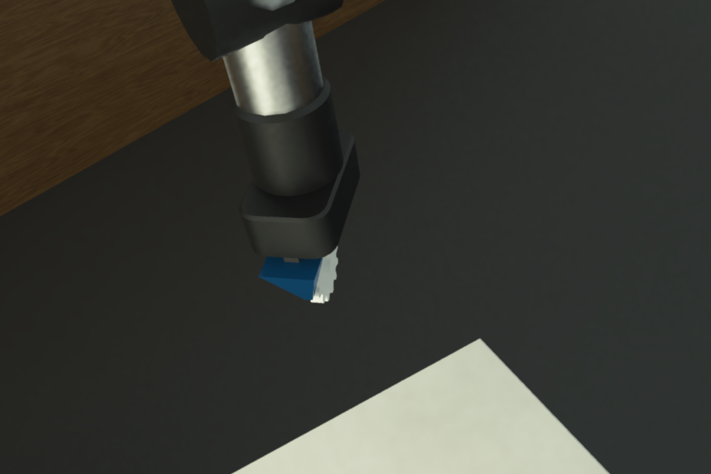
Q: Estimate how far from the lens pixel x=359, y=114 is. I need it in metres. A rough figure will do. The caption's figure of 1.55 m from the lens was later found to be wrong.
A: 2.62
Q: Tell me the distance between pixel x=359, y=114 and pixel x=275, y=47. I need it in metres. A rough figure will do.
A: 2.31
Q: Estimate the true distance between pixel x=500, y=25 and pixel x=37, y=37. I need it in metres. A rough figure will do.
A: 1.94
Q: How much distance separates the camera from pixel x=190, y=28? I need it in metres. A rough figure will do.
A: 0.35
